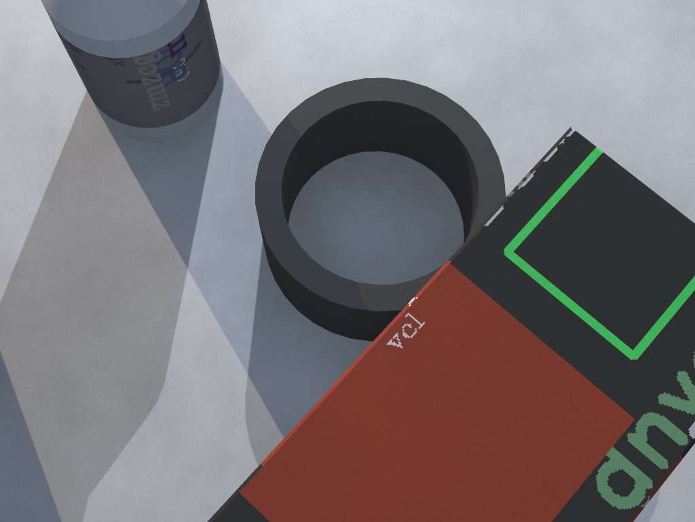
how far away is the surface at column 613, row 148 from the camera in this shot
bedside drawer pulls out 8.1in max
17in
